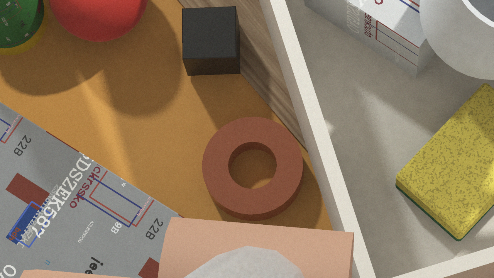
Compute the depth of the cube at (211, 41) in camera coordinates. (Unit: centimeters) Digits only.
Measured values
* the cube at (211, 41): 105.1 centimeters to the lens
105.1
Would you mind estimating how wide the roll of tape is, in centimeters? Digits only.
6.6
